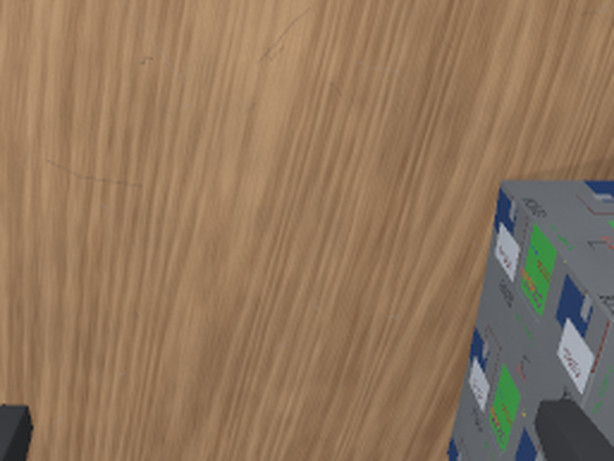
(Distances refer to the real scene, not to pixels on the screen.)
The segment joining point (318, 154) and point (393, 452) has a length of 6.6 inches.
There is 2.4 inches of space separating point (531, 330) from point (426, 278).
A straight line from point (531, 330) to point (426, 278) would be 2.4 inches long.
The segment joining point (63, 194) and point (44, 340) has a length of 2.9 inches.
